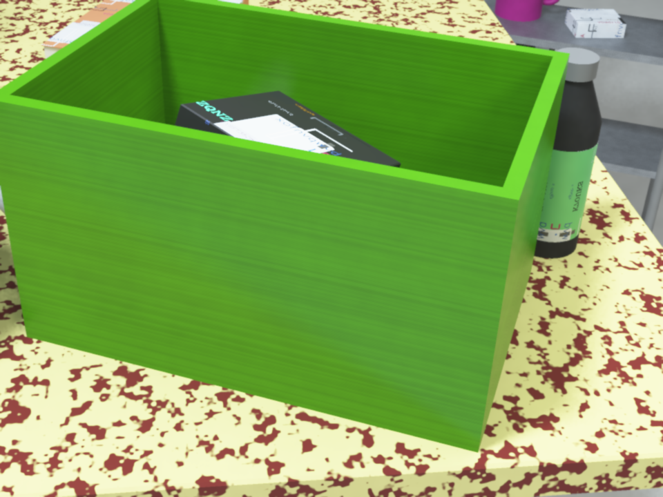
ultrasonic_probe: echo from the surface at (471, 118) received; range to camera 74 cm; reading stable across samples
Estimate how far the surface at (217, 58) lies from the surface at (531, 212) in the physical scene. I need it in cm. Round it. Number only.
29
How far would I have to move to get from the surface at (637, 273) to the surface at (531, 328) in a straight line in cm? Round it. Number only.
13
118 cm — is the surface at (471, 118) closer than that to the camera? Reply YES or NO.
YES
